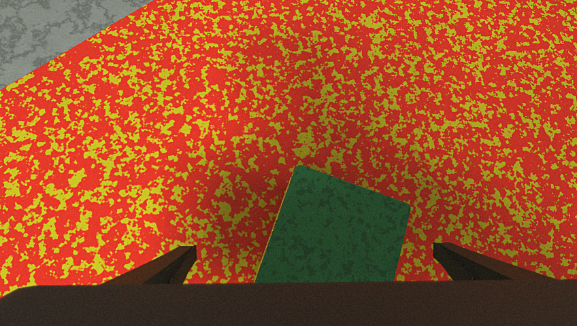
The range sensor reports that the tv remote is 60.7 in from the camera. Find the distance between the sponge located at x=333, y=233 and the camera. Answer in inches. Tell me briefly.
Maybe 6.5 in.
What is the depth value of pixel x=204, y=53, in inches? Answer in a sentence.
It's roughly 8.7 in from the lens.
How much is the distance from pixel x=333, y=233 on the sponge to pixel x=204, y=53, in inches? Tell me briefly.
Just about 5.6 in.
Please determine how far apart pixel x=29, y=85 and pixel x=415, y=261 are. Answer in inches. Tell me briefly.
Estimated: 10 in.
